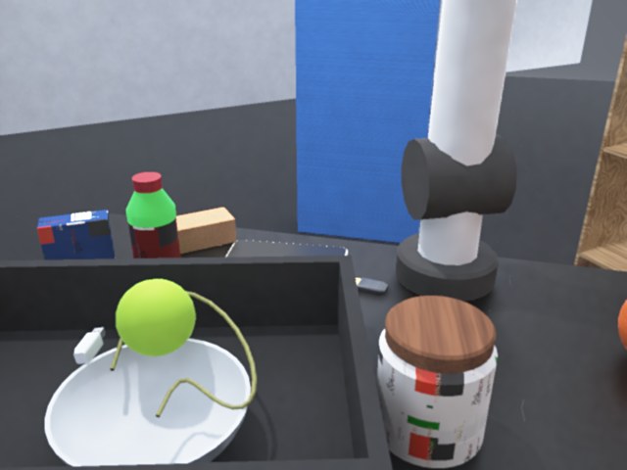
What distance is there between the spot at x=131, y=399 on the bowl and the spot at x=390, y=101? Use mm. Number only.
1538
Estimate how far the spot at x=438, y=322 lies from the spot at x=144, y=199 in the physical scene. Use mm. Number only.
353
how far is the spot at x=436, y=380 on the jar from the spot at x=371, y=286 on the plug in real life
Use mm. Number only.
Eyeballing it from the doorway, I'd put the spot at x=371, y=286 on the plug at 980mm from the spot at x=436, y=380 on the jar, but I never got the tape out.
257
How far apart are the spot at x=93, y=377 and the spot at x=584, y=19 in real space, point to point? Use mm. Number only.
5523
